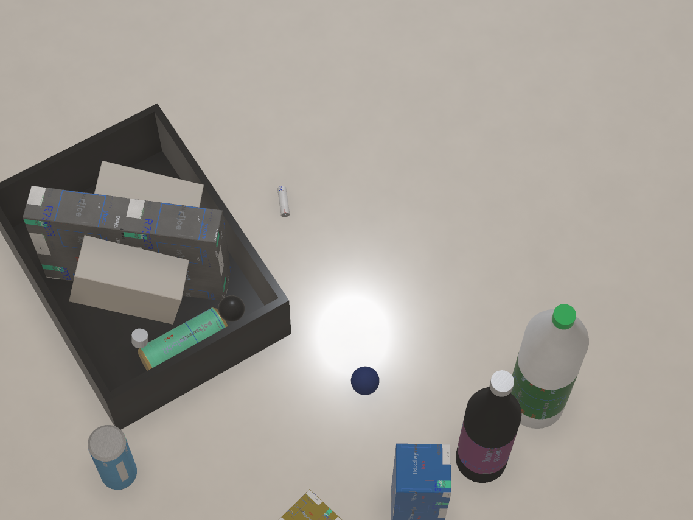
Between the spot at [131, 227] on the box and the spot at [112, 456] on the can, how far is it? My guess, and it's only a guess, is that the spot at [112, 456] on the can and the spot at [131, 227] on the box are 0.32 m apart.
0.33 m

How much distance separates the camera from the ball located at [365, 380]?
2.15 m

